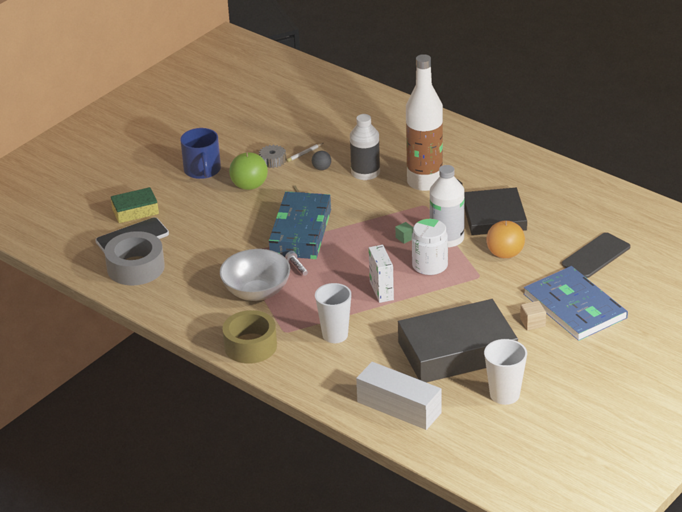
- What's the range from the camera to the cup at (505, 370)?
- 3.25 metres.
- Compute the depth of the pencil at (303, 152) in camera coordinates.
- 3.97 metres.
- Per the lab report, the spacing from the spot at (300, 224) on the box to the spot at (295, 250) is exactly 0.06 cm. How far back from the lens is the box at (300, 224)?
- 3.7 metres.
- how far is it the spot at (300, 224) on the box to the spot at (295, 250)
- It looks closer to 0.06 metres, so I'd double-check that 0.06 cm.
